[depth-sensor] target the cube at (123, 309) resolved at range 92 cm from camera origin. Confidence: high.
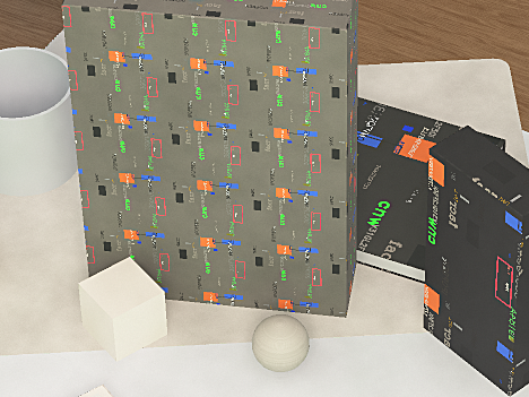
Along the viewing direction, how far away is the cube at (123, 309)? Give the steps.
Depth ≈ 92.0 cm, as given
No estimate is needed, so the answer is 92.0 cm.
